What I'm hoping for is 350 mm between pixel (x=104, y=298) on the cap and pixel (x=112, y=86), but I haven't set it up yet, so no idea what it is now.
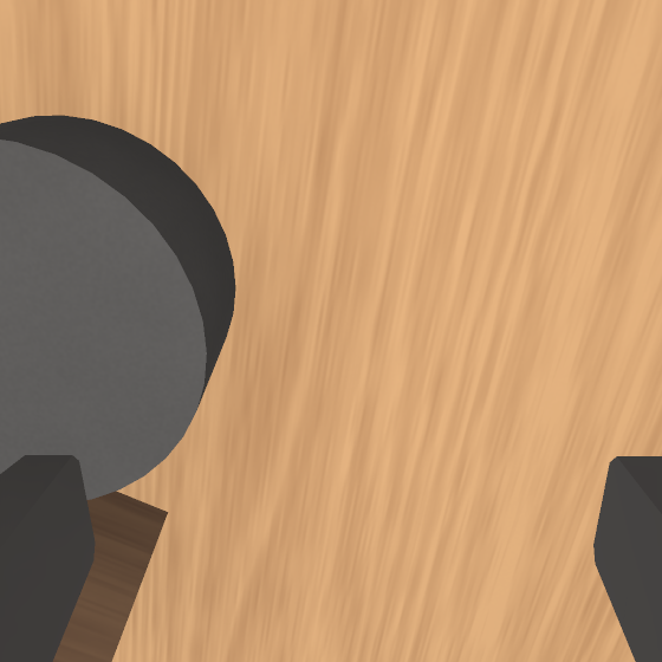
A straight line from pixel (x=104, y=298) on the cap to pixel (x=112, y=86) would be 38 mm long.
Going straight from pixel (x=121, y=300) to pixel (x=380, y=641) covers 105 mm.
